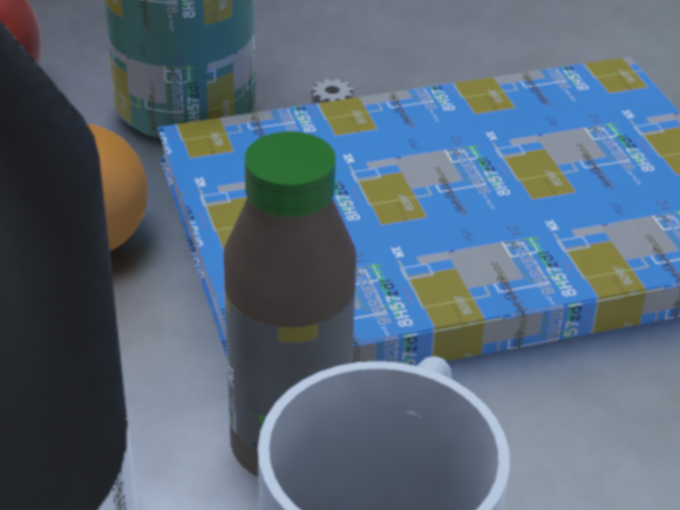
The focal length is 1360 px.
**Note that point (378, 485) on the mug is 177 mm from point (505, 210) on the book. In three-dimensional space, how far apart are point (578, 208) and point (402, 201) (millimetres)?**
68 mm

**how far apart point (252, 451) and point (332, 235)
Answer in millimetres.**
87 mm

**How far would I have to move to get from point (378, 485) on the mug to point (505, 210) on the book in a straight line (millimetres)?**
177 mm

